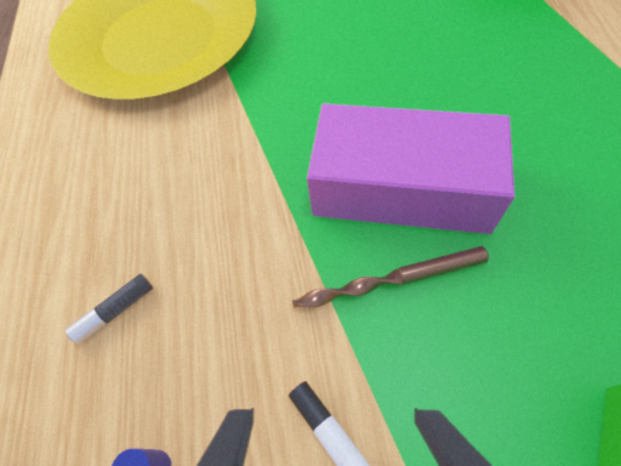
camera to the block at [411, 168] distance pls 20.4 cm
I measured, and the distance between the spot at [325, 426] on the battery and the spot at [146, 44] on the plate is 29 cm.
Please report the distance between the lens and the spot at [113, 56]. 31.4 cm
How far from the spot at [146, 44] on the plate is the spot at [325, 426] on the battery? 29 cm
